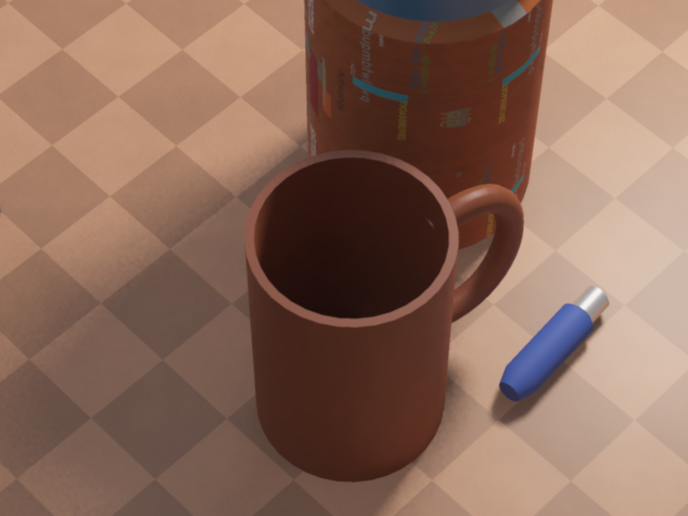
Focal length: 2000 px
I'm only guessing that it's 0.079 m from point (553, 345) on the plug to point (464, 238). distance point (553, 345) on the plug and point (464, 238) 0.056 m
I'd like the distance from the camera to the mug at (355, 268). 0.712 m
